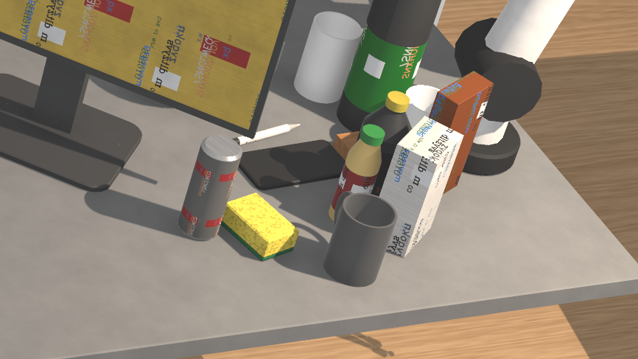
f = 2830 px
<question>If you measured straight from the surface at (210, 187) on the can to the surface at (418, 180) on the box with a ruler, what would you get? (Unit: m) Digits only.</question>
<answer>0.27</answer>
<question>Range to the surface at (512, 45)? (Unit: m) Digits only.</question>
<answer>3.81</answer>
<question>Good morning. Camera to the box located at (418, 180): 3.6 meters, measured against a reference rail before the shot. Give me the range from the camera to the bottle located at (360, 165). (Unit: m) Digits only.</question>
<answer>3.63</answer>
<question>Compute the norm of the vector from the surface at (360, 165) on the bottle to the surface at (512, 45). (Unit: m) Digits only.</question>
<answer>0.3</answer>
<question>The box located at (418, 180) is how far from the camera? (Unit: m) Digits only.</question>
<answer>3.6</answer>
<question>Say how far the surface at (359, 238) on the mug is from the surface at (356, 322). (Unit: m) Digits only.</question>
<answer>0.11</answer>
